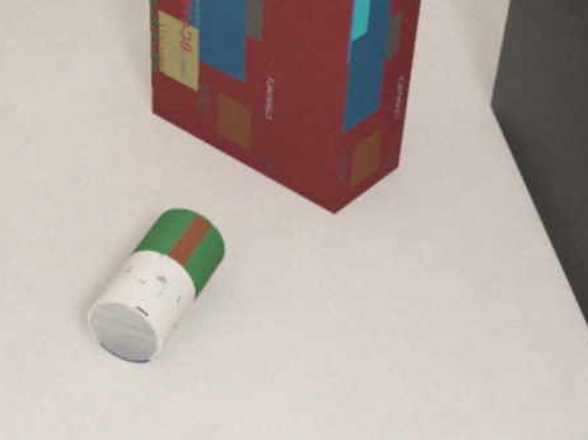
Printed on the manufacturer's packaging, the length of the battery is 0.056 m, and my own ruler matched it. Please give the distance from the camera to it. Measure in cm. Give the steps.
Physical span = 5.6 cm (given)
Edges: (109, 352), (202, 215)
Span in the image = sqrt((202 - 109)^2 + (352 - 215)^2) = 166 px
Focal length ≈ 1320 px
Depth = focal length * physical span / span in the image = 1320 * 5.6 / 166 = 44.5 cm
